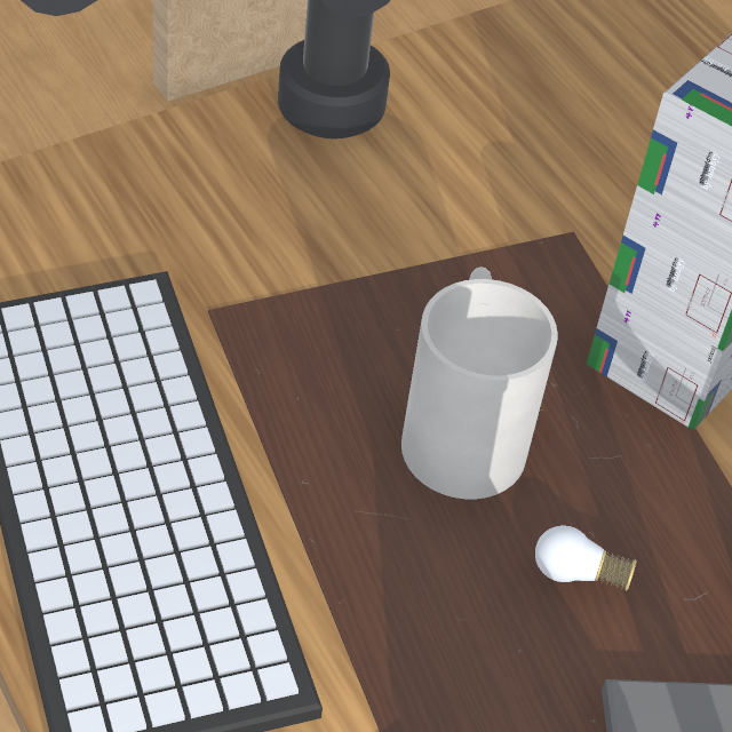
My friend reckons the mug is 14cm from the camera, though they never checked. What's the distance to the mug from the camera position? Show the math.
True span ≈ 6.6 cm
Endpoints: (414, 368), (540, 401)
Apparent span = √((540 - 414)² + (401 - 368)²) = 130 px
Focal length ≈ 1720 px
Depth = focal length × true span / apparent span = 1720 × 6.6 / 130 = 87.3 cm
